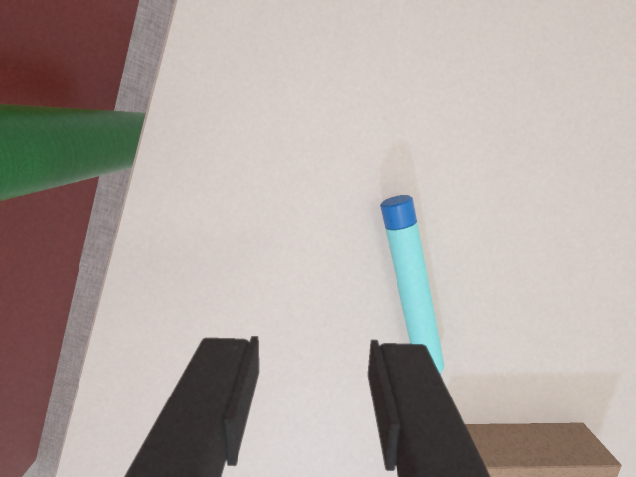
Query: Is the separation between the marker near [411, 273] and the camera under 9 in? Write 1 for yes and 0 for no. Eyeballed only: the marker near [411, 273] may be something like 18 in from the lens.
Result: 1
